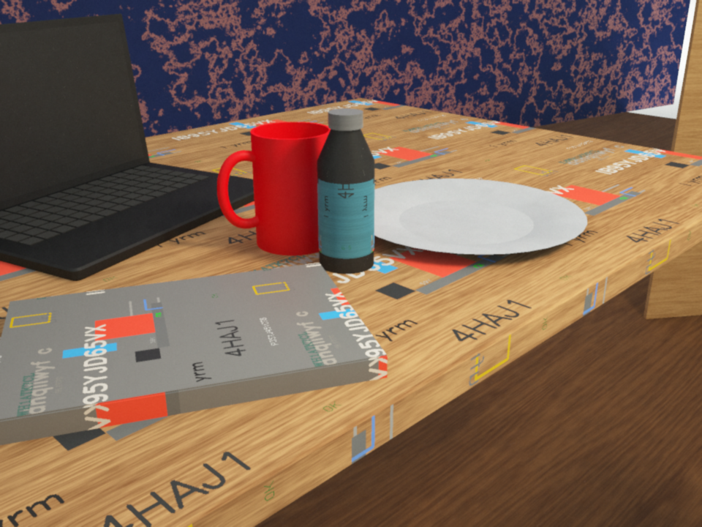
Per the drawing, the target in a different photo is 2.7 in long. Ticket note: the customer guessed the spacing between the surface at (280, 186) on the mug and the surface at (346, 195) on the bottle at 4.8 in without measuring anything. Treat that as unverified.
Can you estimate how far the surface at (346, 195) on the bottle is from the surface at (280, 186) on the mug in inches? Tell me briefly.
approx 3 in
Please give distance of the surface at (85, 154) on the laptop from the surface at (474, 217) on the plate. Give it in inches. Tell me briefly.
18.4 in
